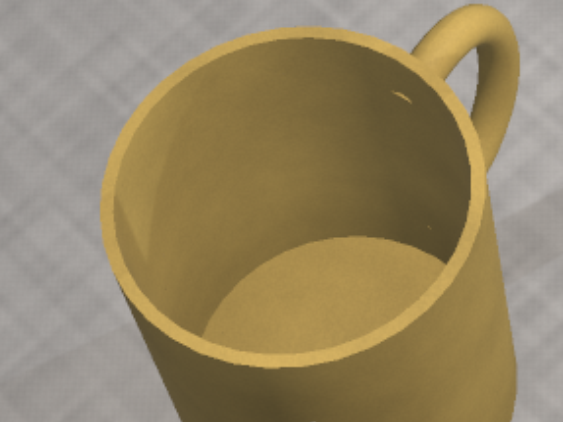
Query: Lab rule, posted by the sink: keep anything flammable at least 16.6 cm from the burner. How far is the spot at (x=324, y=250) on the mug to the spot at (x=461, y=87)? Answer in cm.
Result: Measured in 3D, the distance from the spot at (x=324, y=250) on the mug to the spot at (x=461, y=87) is 6 cm.
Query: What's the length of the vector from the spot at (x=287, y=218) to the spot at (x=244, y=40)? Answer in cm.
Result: The spot at (x=287, y=218) and the spot at (x=244, y=40) are 7.9 cm apart.
